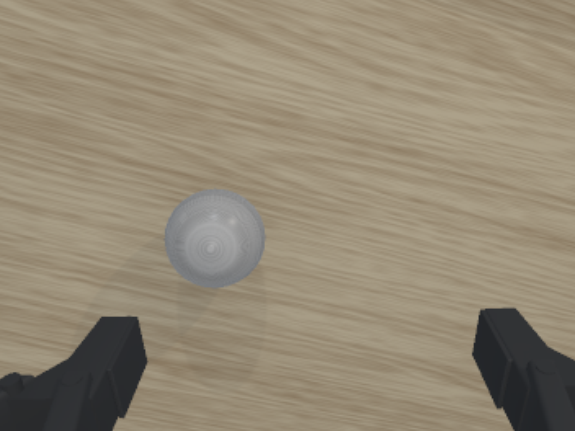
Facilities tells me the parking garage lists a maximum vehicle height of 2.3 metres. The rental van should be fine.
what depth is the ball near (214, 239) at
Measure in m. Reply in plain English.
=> The ball near (214, 239) is at a depth of 0.172 metres.
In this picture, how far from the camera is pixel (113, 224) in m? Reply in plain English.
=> The distance from the camera to pixel (113, 224) is 0.209 metres.
